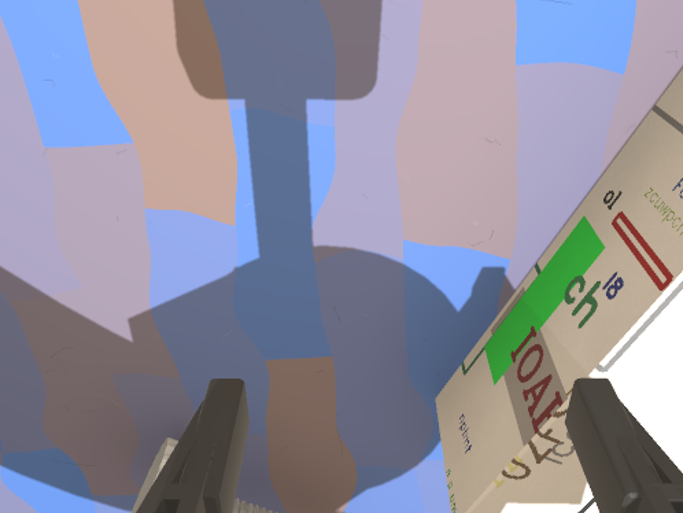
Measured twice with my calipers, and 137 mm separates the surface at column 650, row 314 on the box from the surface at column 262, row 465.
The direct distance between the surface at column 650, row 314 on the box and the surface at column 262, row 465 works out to 137 mm.
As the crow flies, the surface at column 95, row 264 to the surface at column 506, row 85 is 114 mm.
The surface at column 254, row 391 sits 189 mm from the camera.
